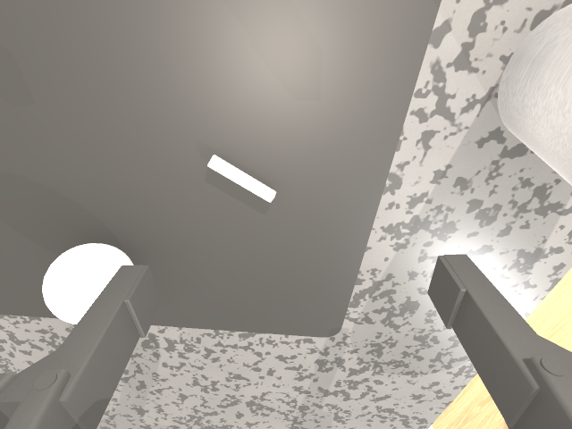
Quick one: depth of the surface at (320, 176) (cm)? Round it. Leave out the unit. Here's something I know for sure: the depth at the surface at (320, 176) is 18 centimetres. 18
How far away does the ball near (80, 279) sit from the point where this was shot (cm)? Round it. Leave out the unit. 17
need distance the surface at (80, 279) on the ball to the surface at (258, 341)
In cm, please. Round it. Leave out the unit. 15
